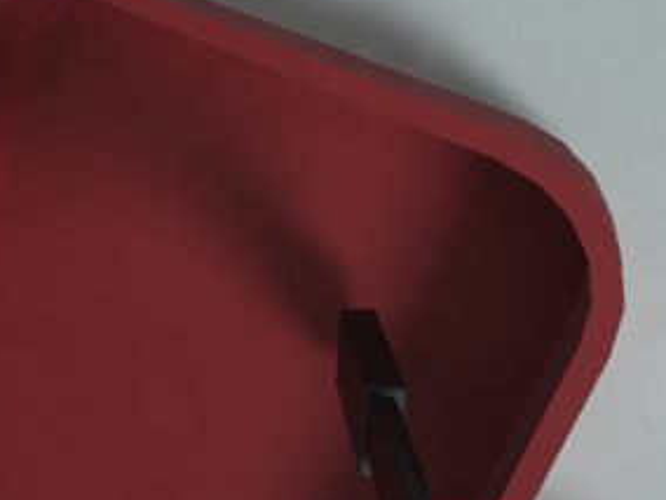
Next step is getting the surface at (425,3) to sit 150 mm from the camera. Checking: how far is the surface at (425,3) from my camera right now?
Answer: 151 mm
